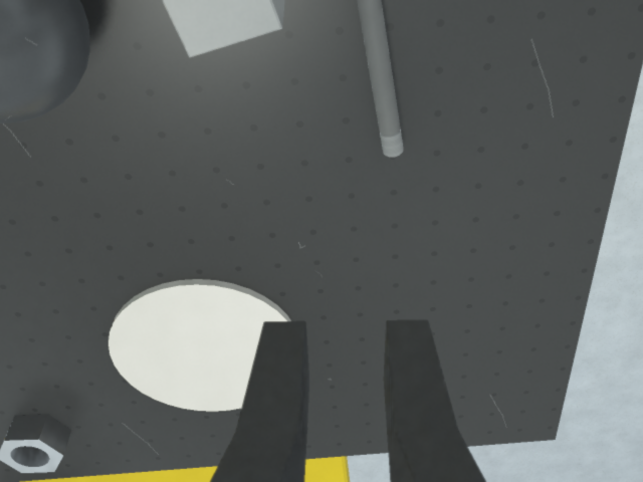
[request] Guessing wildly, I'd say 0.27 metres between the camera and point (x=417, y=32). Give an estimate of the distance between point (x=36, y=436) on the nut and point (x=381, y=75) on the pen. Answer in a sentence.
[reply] My estimate is 0.277 metres.
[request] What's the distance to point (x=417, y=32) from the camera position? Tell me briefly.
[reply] 0.246 metres.
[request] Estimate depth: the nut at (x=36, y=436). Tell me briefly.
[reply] Roughly 0.374 metres.
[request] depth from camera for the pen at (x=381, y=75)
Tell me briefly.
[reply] 0.248 metres.
